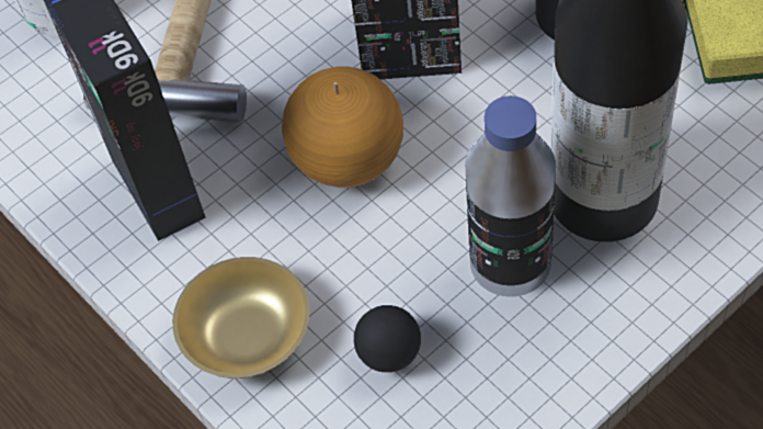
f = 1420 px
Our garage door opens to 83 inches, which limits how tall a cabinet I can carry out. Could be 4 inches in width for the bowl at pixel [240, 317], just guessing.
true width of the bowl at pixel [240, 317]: 3 inches
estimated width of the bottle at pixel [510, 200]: 2 inches
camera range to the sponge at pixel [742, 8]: 40 inches
